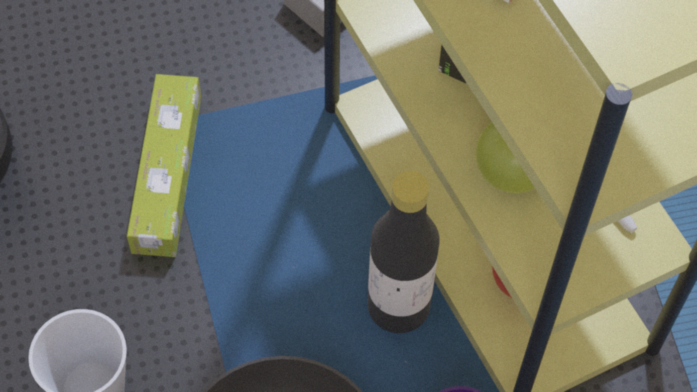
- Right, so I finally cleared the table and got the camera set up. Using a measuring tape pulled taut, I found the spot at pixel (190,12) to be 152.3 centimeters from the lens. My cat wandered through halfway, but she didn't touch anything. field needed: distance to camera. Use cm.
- The camera is 152.3 centimeters from the spot at pixel (190,12).
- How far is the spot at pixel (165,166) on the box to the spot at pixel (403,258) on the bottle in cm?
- I get 29.7 centimeters.
